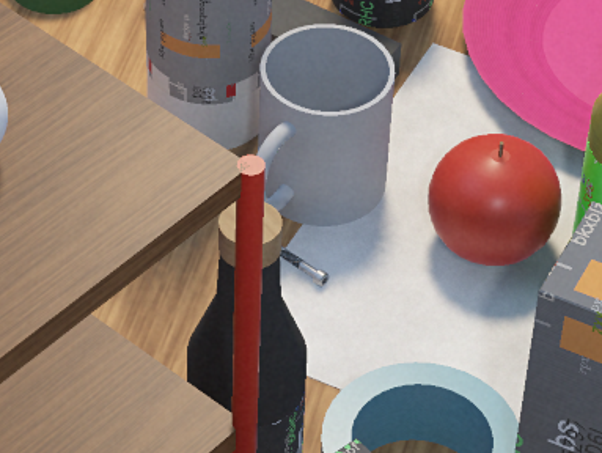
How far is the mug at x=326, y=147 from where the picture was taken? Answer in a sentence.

The z-distance from the camera to the mug at x=326, y=147 is 1447 mm.

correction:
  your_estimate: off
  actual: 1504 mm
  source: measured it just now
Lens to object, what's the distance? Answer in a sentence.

The range from the camera to the mug at x=326, y=147 is 1504 mm.

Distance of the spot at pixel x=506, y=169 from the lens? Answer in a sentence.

The range from the camera to the spot at pixel x=506, y=169 is 1488 mm.

